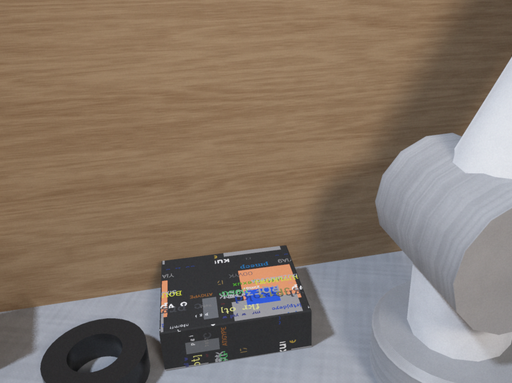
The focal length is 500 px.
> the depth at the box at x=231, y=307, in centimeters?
32
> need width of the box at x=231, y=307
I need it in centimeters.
9
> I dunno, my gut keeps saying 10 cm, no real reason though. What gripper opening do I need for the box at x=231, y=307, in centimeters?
9
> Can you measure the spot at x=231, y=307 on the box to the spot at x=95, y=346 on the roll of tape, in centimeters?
9
